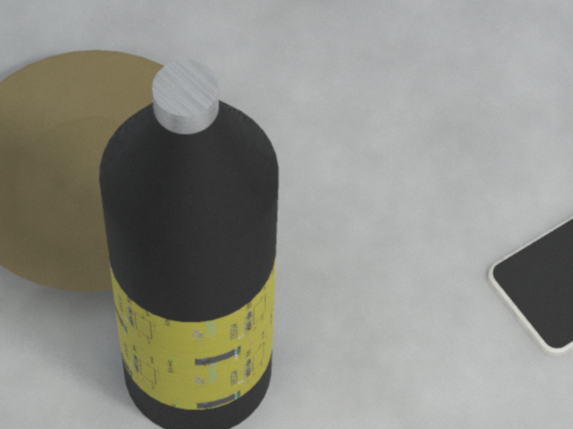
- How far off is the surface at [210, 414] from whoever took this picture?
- 1.105 m.
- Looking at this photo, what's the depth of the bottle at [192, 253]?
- 0.928 m.
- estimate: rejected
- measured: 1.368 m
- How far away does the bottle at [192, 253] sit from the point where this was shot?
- 1.368 m.
